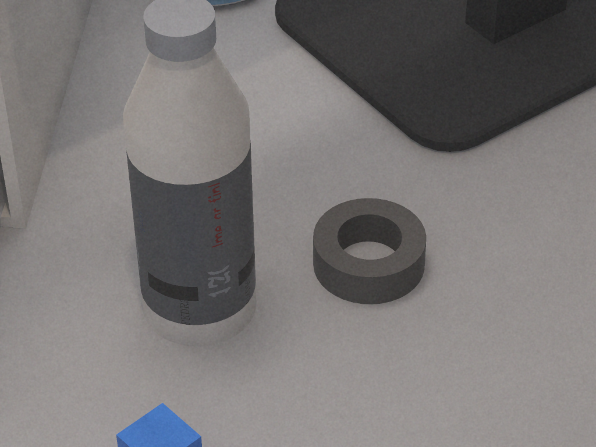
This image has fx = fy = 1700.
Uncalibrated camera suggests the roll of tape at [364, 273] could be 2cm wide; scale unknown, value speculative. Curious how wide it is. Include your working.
Distance ~ 83.1 cm
Edges: (313, 251), (425, 251)
Span in pixels = 425 - 313 = 112 px
Real span = distance * span in pixels / focal length = 83.1 * 112 / 1700 = 5.5 cm
